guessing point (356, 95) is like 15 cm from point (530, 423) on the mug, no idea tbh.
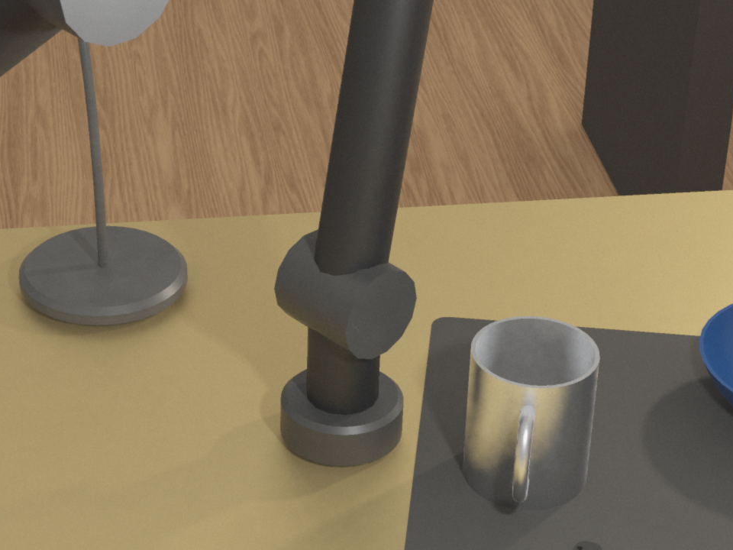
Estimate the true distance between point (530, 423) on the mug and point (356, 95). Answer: 24 cm
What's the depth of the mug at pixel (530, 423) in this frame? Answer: 135 cm
